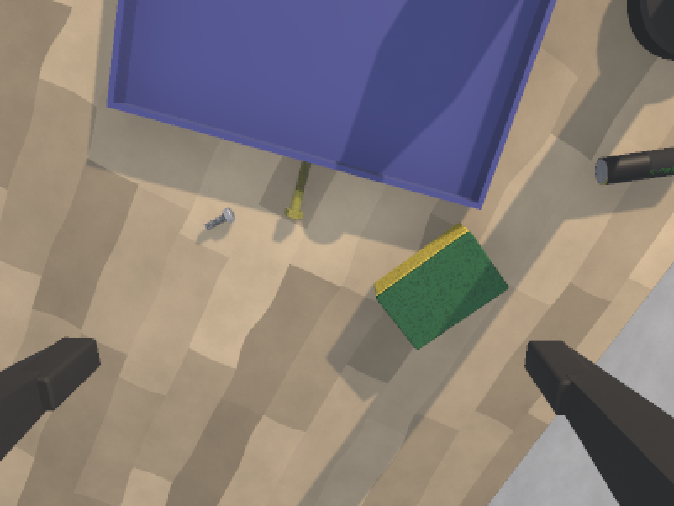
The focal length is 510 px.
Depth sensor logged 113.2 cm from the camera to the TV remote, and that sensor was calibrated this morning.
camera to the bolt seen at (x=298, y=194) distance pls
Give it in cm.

approximately 39.6 cm

